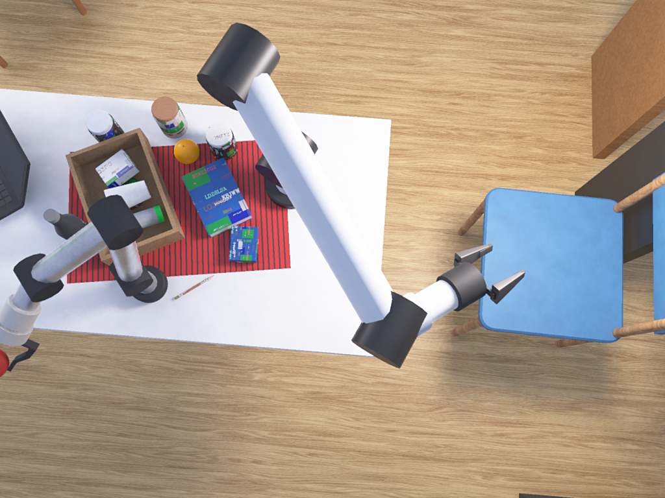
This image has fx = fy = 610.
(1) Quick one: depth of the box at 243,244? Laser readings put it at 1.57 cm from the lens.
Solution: It looks closer to 1.57 m, so I'd double-check that 1.57 cm.
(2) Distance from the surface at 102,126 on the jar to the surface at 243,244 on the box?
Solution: Close to 0.46 m.
